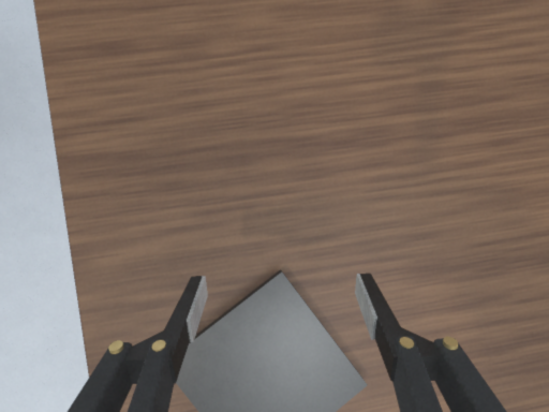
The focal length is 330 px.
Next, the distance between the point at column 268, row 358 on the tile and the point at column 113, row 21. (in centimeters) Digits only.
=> 25.3
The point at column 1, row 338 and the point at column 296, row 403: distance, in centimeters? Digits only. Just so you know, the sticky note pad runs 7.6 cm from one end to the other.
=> 112.1
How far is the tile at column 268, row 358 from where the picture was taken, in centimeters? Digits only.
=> 22.3
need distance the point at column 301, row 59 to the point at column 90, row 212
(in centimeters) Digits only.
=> 18.2
